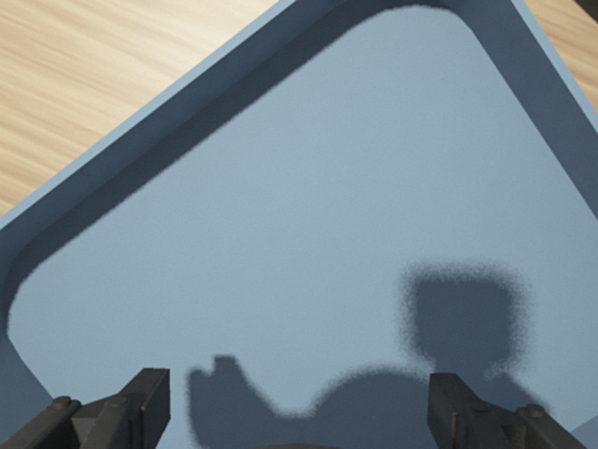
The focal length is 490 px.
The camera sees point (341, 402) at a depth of 222 mm.
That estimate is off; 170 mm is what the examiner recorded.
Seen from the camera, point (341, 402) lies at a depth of 170 mm.
